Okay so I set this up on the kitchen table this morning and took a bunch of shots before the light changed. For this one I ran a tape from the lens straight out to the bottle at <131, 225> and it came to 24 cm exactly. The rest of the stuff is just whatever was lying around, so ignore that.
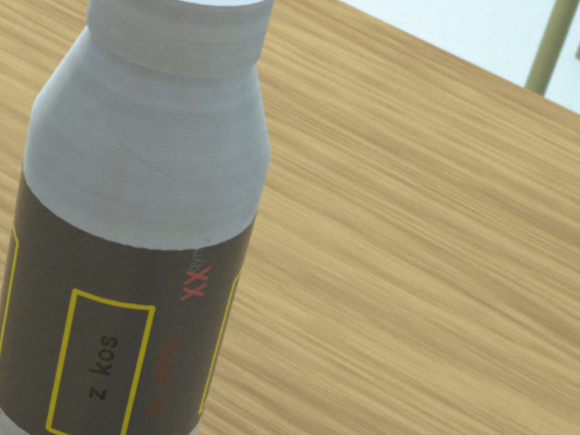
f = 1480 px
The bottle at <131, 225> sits 24 cm from the camera.
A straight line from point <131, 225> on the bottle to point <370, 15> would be 27 cm long.
